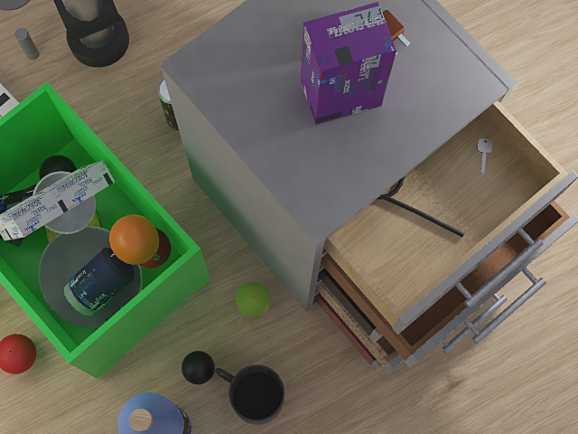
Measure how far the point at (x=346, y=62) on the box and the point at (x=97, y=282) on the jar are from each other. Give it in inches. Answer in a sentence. As the crow flies, the point at (x=346, y=62) on the box to the point at (x=97, y=282) on the jar is 26.4 inches.
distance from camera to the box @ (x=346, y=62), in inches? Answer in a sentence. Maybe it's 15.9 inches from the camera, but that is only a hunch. In camera coordinates, the box @ (x=346, y=62) has a depth of 40.8 inches.
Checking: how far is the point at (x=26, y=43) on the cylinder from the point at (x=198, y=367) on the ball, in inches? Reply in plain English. Straight-line distance, the point at (x=26, y=43) on the cylinder to the point at (x=198, y=367) on the ball: 26.6 inches.
